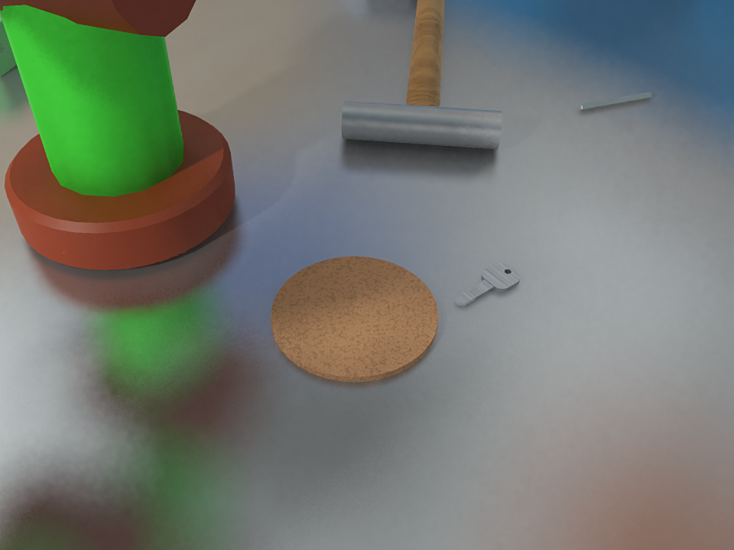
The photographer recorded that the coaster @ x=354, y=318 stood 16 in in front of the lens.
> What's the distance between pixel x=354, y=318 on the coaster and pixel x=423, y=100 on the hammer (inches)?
approximately 8.1 in
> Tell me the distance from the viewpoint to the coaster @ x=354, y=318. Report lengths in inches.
16 in
